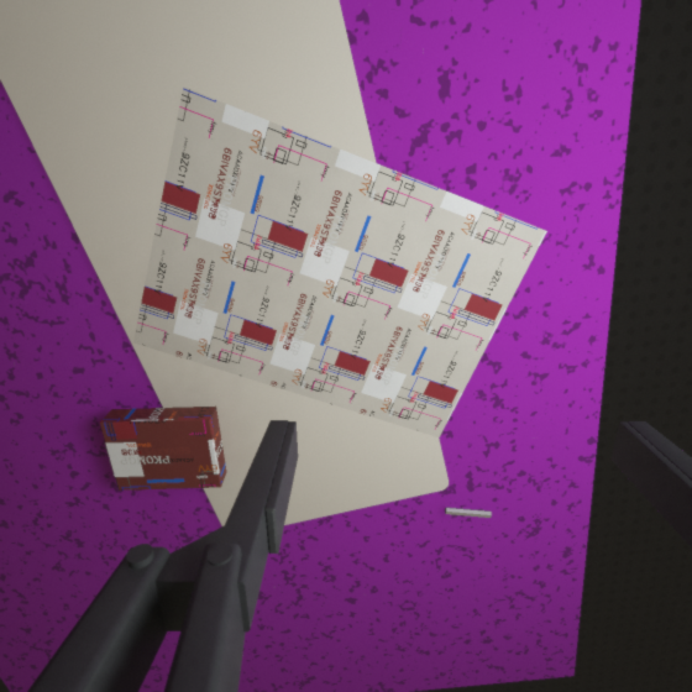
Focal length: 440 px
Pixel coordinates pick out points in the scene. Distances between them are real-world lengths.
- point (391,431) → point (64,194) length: 13.4in
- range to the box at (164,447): 15.9in
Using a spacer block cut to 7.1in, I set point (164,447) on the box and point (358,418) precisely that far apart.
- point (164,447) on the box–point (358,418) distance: 7.1in
